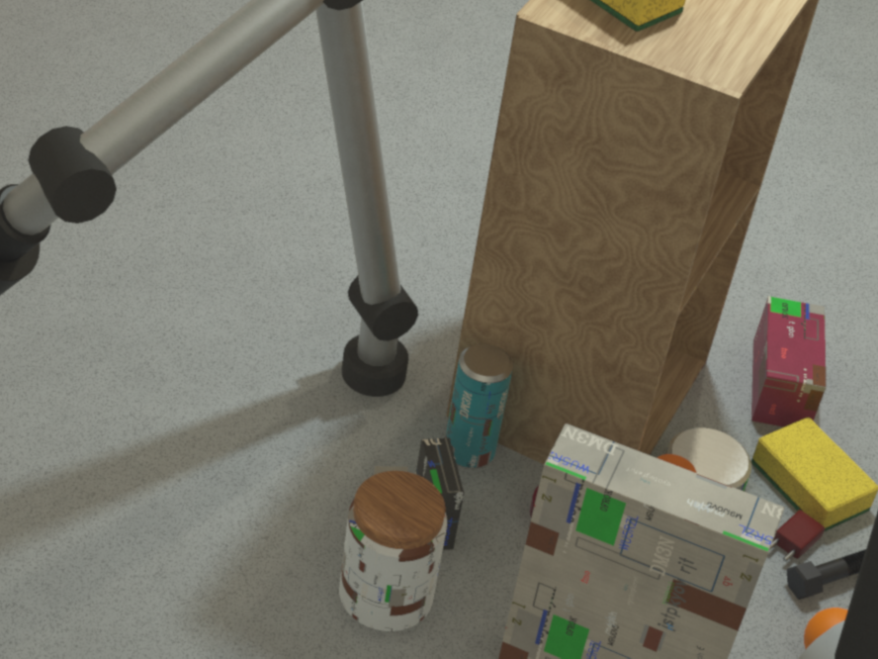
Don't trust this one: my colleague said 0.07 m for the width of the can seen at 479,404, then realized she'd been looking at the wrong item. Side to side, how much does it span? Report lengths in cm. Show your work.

Depth ≈ 173.3 cm
Endpoints: (452, 401), (504, 410)
Span in pixels = sqrt((504 - 452)^2 + (410 - 401)^2) = 53 px
Focal length ≈ 1750 px
Physical span = depth * span in pixels / focal length = 173.3 * 53 / 1750 = 5.2 cm
